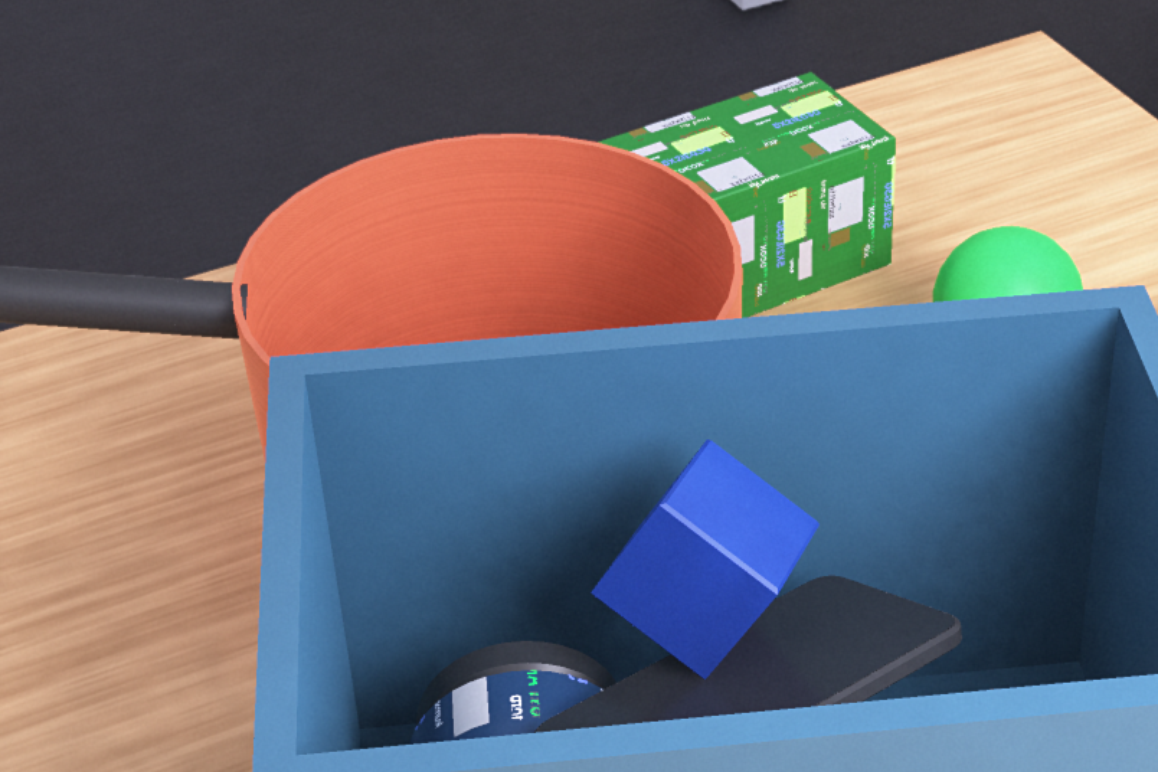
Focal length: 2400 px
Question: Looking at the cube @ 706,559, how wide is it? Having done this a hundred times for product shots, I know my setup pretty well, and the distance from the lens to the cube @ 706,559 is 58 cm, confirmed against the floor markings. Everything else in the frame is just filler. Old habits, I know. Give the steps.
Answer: Depth ≈ 58.0 cm (given)
Opposite edges: (649, 515), (768, 606)
Apparent span = sqrt((768 - 649)^2 + (606 - 515)^2) = 150 px
True span = depth * apparent span / focal length = 58.0 * 150 / 2400 = 3.6 cm
